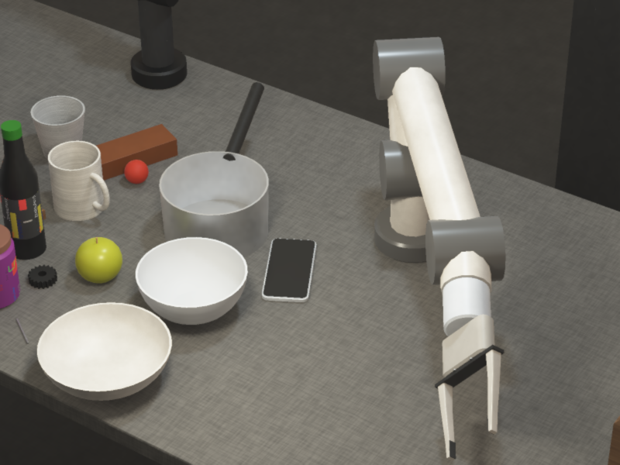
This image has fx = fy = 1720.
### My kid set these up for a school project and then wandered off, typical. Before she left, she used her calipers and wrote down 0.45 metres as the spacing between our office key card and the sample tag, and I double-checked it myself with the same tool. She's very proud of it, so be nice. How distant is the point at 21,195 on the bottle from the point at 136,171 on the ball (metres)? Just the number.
0.26

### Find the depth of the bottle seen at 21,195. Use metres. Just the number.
2.6

